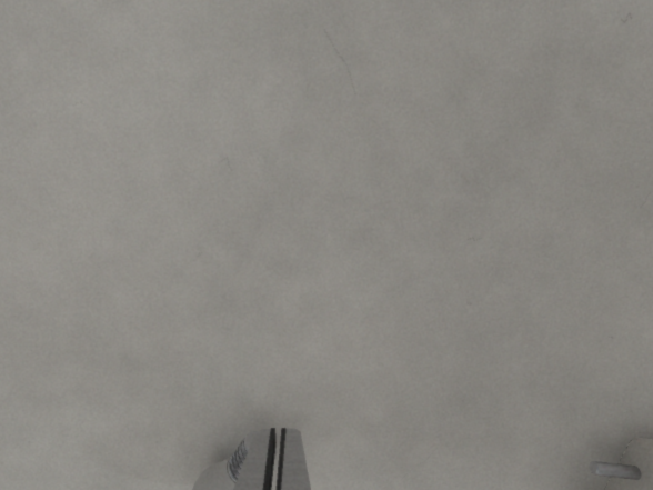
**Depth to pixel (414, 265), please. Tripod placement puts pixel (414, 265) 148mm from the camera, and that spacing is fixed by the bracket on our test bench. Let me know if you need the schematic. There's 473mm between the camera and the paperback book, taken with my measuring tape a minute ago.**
148mm

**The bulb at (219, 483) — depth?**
155mm

